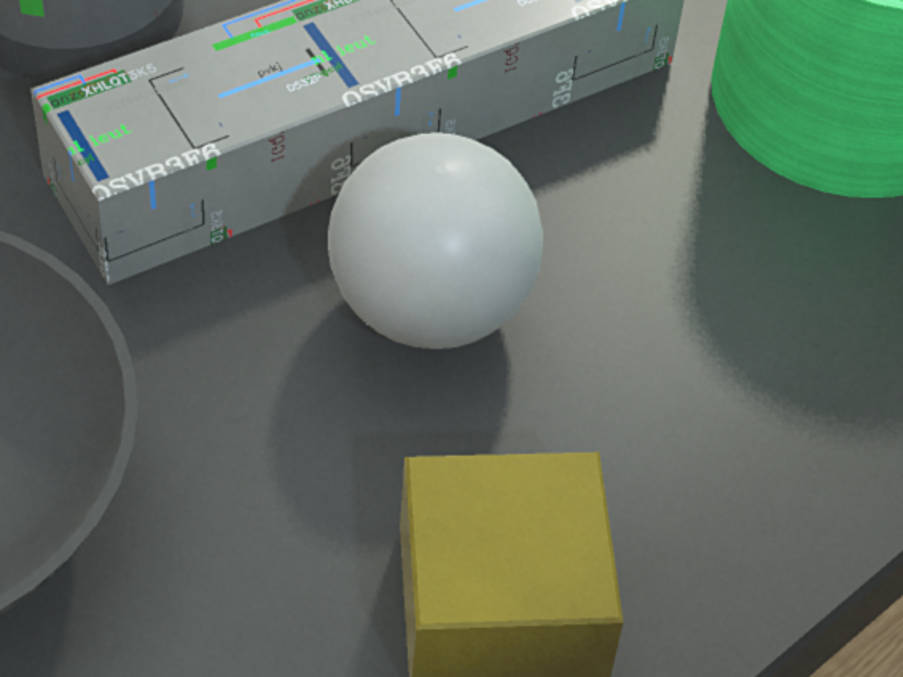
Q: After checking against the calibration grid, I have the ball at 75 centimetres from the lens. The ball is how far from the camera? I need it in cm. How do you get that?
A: Distance from the camera ~ 75.0 cm (your figure)
So the depth is 75.0 cm.
